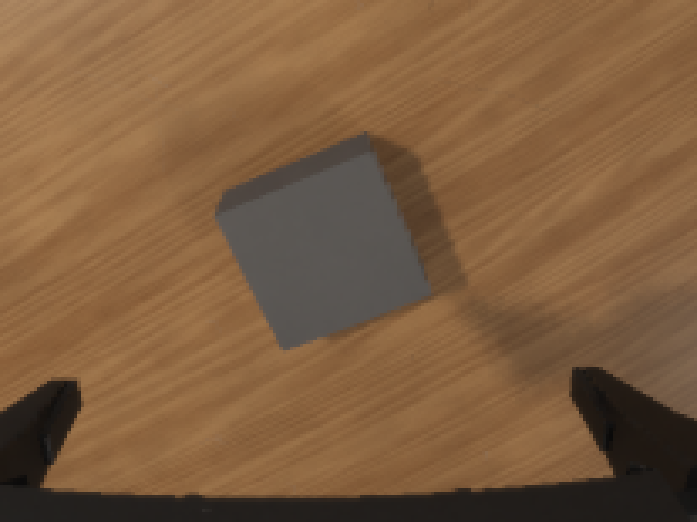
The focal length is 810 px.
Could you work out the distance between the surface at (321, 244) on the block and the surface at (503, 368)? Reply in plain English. Measured point to point, the surface at (321, 244) on the block and the surface at (503, 368) are 111mm apart.
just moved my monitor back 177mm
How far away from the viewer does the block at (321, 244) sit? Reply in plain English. Relative to the camera, the block at (321, 244) sits at a depth of 294mm.
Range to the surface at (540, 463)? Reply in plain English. The depth at the surface at (540, 463) is 373mm.
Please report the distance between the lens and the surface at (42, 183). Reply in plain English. Seen from the camera, the surface at (42, 183) lies at a depth of 314mm.
